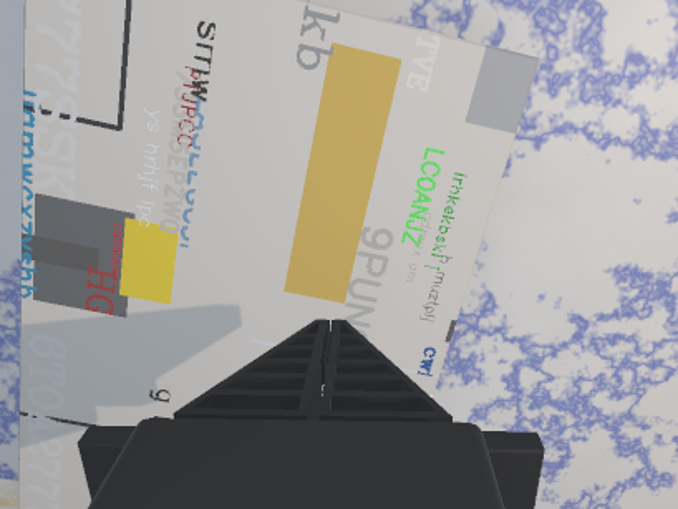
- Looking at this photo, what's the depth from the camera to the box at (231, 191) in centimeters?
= 18.3
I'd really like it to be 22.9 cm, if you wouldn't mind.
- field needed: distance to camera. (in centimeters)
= 18.3
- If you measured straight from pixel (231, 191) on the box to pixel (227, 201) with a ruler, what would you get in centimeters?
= 0.4
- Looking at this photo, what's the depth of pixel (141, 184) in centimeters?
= 18.3
